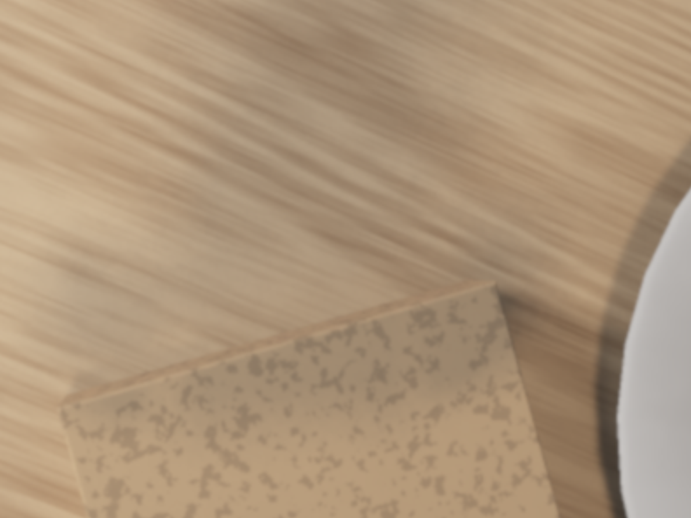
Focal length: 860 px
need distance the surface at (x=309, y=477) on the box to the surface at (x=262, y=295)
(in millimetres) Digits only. 55
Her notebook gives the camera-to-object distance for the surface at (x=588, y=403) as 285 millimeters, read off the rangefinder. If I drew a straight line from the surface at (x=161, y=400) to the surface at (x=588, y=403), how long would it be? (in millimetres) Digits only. 139
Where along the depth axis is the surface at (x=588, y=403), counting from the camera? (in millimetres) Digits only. 285
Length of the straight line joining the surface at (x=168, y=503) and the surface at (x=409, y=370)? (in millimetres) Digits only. 76
